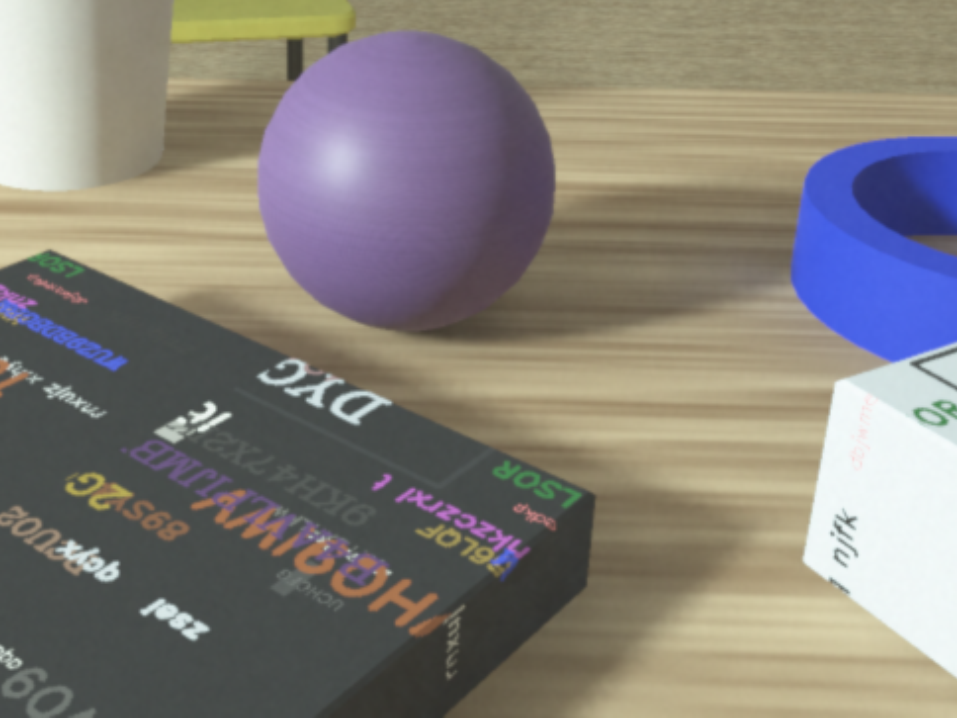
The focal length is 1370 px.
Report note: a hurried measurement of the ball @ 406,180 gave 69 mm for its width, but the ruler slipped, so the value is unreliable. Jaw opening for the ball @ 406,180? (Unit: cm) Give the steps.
Distance ≈ 29.3 cm
Opposite edges: (258, 181), (554, 181)
Apparent span = 554 - 258 = 296 px
Physical span = distance · apparent span / focal length = 29.3 · 296 / 1370 = 6.3 cm
